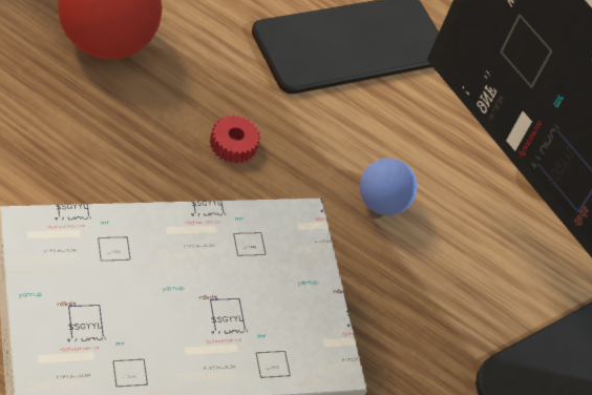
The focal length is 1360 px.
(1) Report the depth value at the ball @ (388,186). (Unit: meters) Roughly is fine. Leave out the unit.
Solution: 0.99
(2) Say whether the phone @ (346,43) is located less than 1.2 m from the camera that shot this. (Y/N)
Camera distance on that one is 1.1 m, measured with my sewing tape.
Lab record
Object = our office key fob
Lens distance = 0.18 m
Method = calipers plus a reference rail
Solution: Y
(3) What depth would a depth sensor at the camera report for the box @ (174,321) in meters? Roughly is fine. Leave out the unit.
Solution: 0.85
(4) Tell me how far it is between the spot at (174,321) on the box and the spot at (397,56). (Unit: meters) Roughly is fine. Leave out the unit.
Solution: 0.35
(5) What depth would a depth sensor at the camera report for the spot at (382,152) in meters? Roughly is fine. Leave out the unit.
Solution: 1.05
